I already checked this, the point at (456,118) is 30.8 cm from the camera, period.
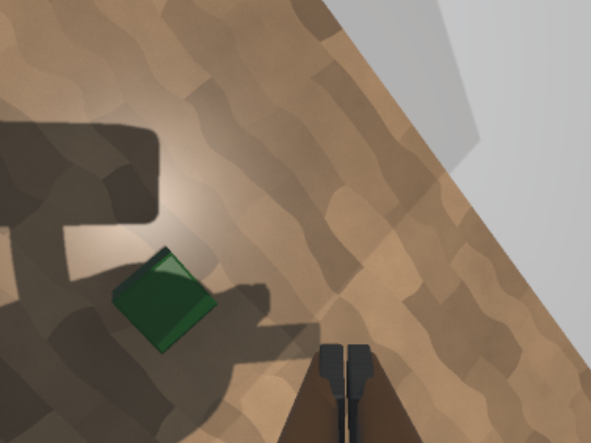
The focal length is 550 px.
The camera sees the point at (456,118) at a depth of 30.8 cm.
